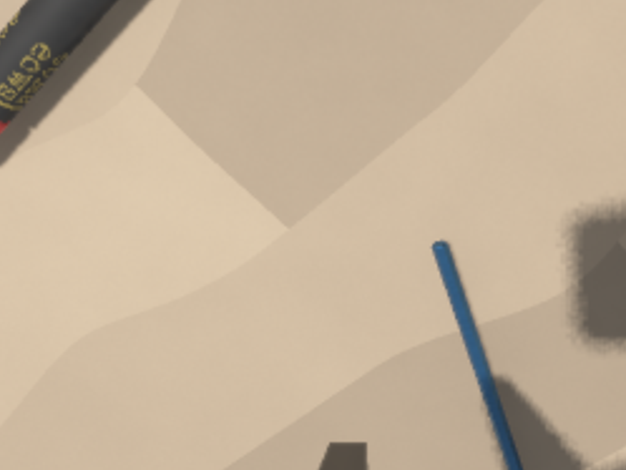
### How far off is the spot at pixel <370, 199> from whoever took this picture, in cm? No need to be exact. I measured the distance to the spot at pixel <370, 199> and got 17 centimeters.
17 centimeters

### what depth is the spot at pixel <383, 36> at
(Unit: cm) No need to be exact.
16 centimeters

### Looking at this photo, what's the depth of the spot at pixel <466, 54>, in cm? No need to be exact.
16 centimeters

